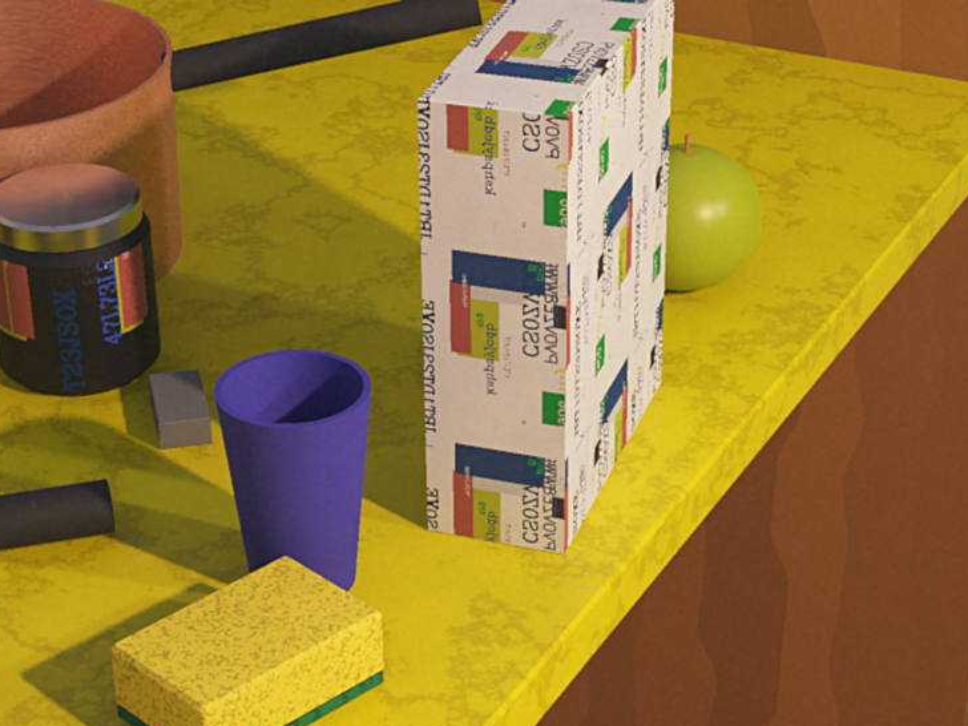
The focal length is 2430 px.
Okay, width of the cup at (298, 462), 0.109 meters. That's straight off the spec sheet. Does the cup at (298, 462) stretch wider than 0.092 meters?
Yes
